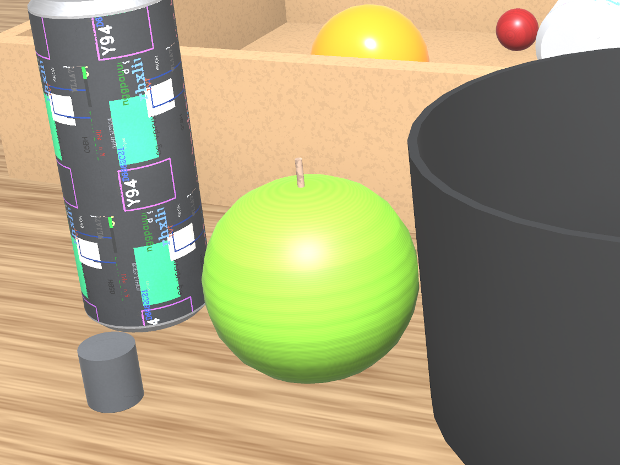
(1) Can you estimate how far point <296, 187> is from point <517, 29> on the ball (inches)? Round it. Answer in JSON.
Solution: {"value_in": 14}
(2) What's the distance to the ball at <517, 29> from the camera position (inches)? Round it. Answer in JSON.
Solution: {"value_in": 30}
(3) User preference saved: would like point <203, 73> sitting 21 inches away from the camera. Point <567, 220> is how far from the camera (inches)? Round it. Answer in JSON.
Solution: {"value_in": 19}
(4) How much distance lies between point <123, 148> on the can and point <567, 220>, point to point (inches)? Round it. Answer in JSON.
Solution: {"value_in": 7}
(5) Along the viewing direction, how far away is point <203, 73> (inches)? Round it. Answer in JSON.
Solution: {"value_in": 23}
